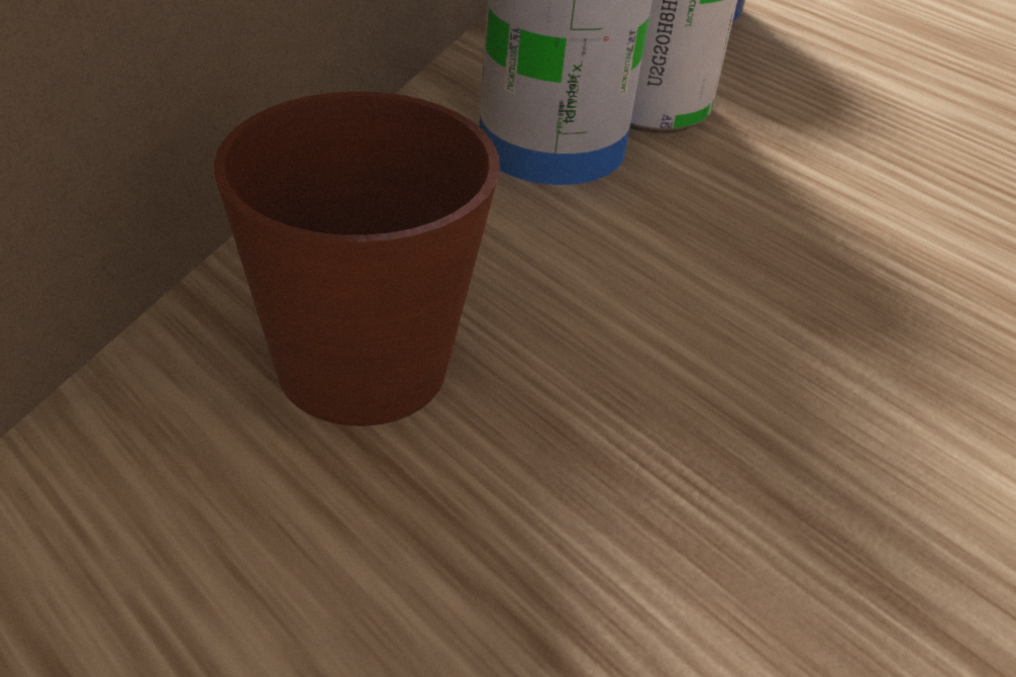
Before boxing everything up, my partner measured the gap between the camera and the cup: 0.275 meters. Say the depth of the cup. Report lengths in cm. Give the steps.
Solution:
Depth ~ 27.5 cm (as stated)
No estimate is needed, so the answer is 27.5 cm.
